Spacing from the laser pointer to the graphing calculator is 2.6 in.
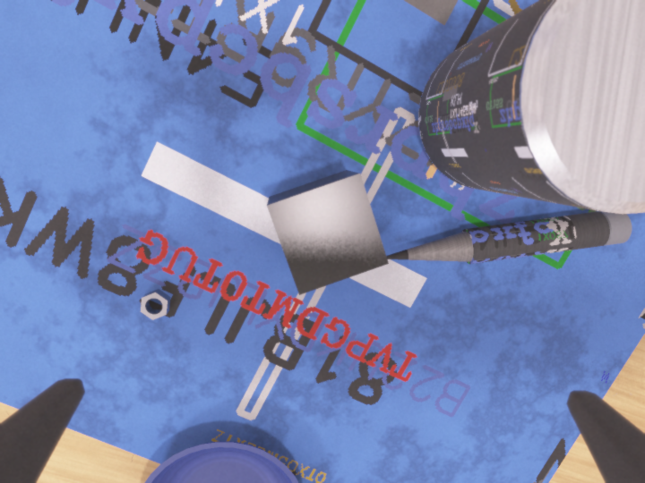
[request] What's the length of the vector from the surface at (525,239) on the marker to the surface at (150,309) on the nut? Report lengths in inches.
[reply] 7.7
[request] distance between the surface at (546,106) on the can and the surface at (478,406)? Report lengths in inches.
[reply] 7.7
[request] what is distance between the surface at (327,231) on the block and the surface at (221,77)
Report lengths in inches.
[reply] 3.7
